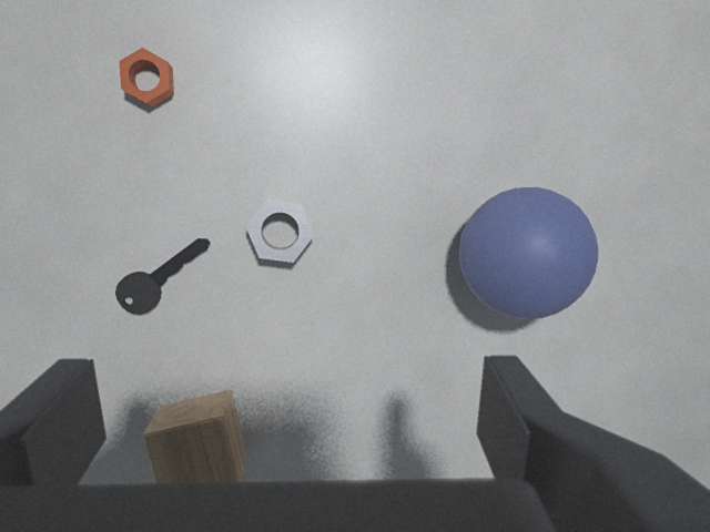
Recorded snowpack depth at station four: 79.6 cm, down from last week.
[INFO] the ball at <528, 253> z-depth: 20.3 cm.
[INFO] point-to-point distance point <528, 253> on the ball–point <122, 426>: 19.5 cm.
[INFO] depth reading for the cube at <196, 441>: 21.8 cm.
